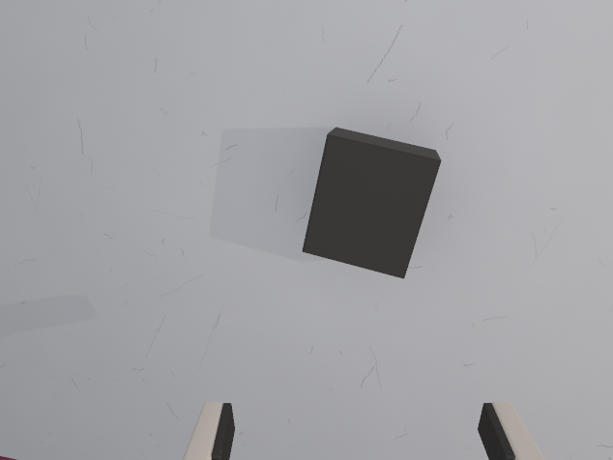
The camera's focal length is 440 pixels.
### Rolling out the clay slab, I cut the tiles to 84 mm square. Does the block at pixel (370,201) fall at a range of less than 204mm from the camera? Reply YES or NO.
YES.

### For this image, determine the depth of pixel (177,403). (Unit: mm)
266mm.

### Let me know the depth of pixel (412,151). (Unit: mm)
172mm.

